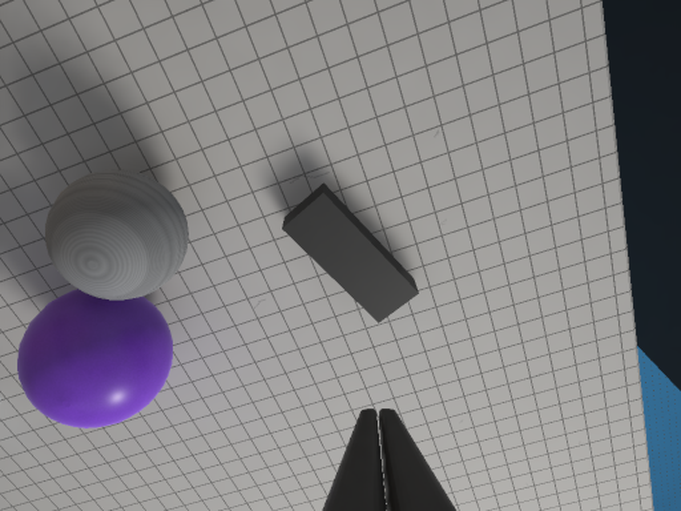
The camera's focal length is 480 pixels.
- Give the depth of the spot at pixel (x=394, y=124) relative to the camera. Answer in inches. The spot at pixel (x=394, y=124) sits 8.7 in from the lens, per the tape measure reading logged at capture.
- 8.7 in
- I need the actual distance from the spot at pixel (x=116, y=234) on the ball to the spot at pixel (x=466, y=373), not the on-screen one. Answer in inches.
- 8 in
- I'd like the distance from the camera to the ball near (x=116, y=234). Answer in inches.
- 7.3 in
